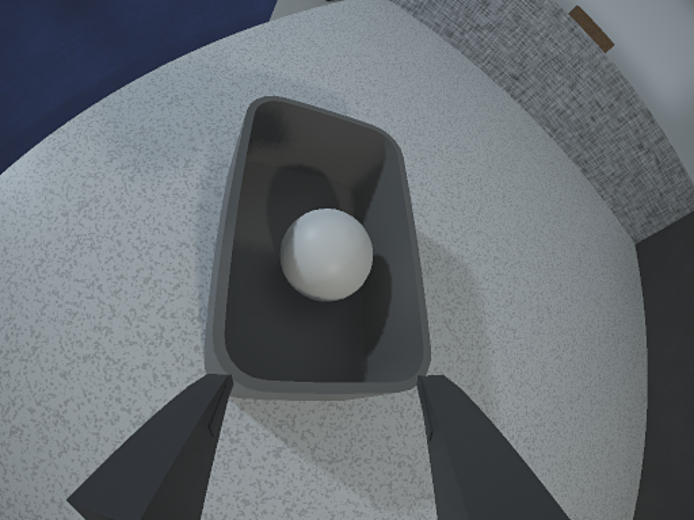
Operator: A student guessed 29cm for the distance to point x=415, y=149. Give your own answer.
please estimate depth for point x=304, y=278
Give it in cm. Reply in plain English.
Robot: The camera is 22.5 centimeters from point x=304, y=278.
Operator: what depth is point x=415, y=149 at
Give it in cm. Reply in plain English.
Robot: About 41.8 centimeters from the camera.
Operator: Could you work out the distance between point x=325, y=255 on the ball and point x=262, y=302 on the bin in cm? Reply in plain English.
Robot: The distance is about 6.8 centimeters.
